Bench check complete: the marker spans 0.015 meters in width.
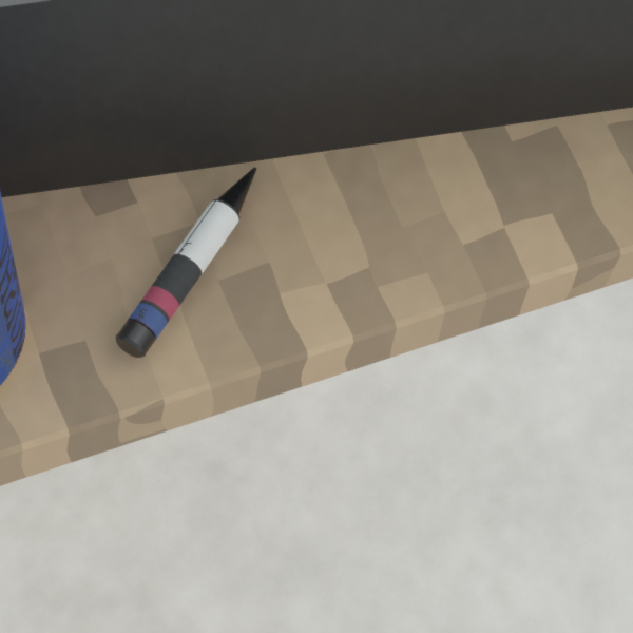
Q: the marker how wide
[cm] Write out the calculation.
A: Actual span ≈ 1.5 cm (your figure)
Answer: 1.5 cm
